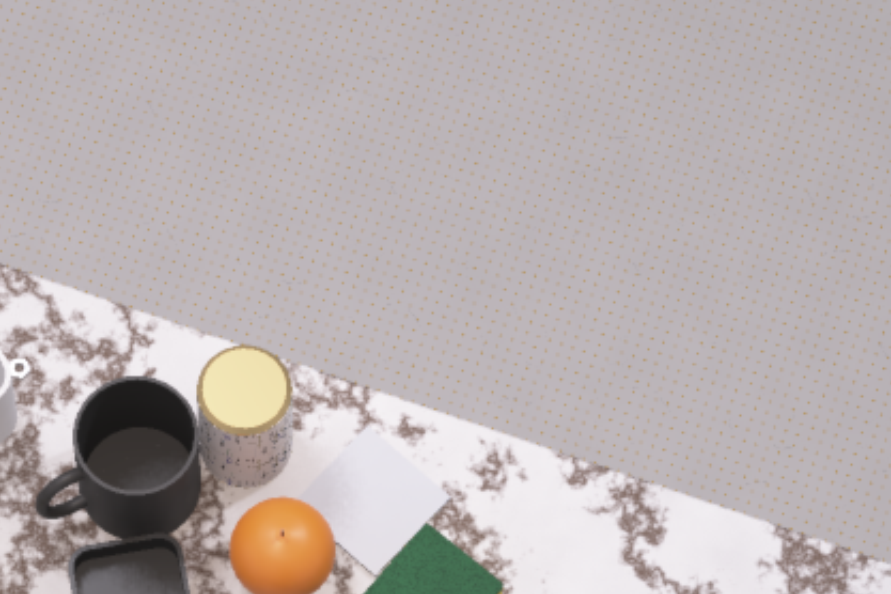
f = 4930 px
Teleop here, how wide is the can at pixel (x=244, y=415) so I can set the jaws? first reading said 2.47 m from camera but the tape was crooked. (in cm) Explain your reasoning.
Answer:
Depth ≈ 338.8 cm
Opposite edges: (199, 416), (291, 416)
Apparent size = 291 - 199 = 92 px
Real size = depth × apparent size / focal length = 338.8 × 92 / 4930 = 6.3 cm
